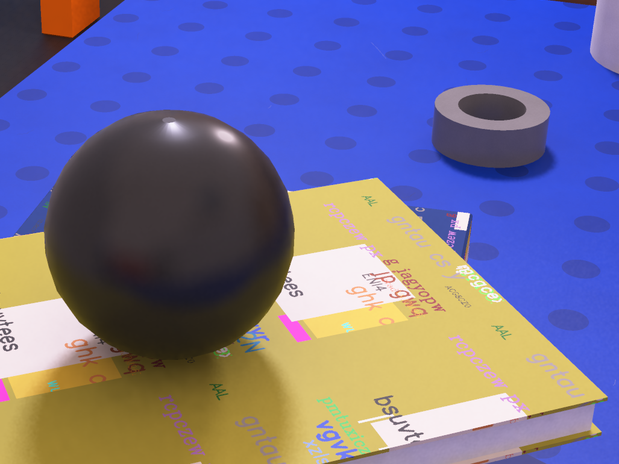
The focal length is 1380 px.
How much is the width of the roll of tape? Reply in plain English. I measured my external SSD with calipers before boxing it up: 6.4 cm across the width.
It's about 5.2 cm across.

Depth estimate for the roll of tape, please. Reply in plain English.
Maybe 63.1 cm.

